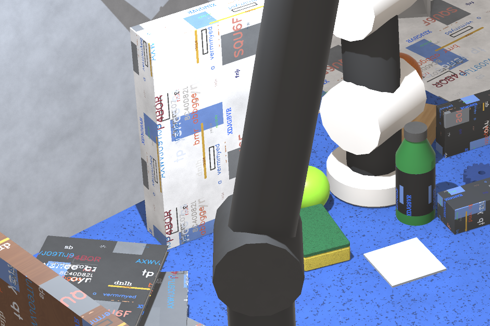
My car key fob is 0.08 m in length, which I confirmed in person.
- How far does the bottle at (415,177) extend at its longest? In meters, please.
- 0.14 m.
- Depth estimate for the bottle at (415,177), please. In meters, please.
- 2.43 m.
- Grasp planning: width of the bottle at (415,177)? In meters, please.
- 0.05 m.
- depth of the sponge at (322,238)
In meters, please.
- 2.4 m.
